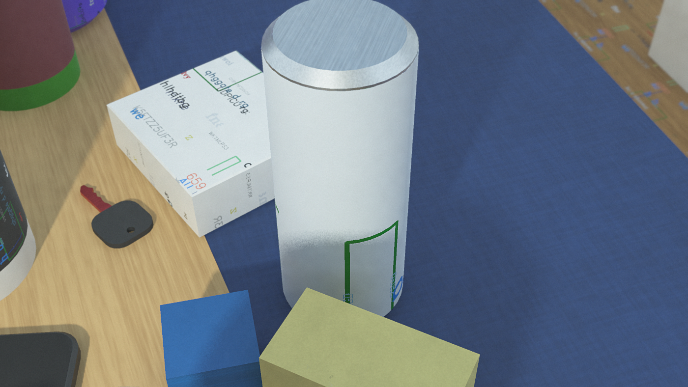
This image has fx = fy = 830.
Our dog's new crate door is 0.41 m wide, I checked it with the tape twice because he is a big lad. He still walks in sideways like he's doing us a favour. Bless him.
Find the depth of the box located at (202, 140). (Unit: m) 0.401 m
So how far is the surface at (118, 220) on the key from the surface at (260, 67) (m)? 0.142 m
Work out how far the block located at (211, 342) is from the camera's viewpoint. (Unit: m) 0.309 m
